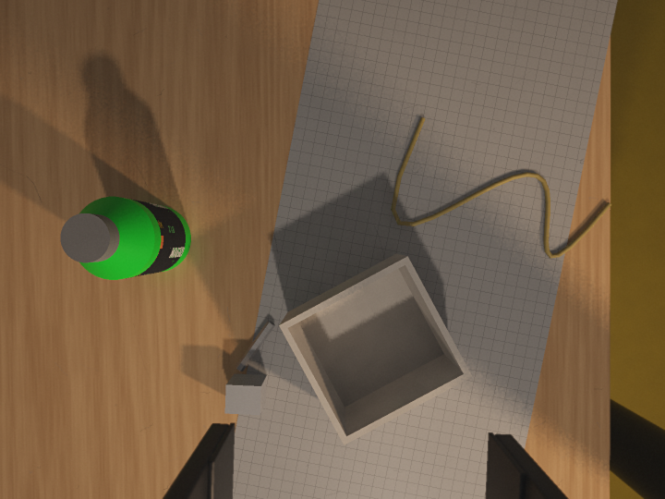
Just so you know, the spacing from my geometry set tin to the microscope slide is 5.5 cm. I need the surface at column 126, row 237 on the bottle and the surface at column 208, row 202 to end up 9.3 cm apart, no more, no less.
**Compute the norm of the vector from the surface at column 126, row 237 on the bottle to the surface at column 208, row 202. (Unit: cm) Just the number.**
10.7

